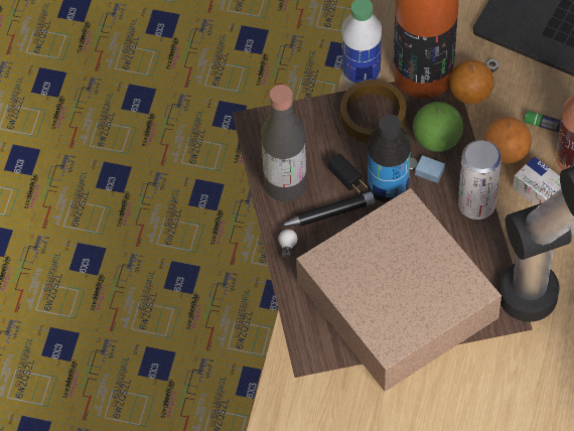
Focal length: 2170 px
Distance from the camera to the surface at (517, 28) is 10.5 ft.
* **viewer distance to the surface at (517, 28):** 10.5 ft
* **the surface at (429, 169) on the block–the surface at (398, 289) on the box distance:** 0.8 ft
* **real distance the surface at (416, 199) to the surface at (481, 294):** 0.6 ft
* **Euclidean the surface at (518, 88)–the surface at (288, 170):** 1.3 ft
